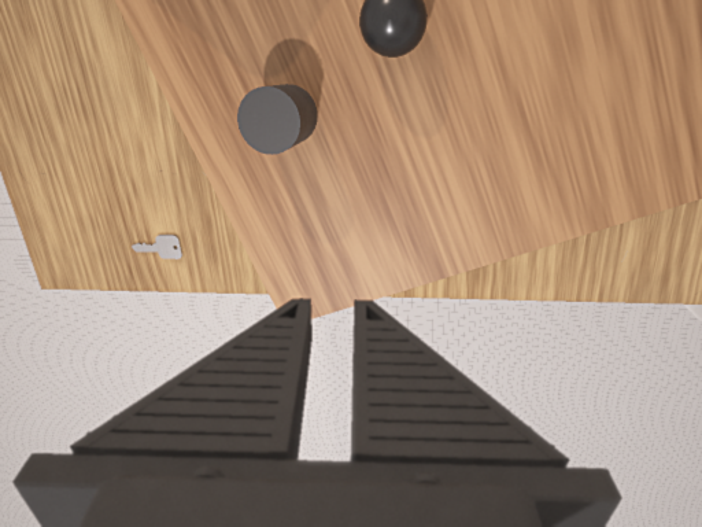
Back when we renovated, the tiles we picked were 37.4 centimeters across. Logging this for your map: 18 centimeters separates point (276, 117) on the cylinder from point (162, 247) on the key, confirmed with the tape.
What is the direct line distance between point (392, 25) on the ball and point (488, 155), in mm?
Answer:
116 mm
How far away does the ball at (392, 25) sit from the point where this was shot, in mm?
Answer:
275 mm
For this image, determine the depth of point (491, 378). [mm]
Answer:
1136 mm
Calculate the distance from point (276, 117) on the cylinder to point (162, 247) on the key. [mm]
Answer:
180 mm
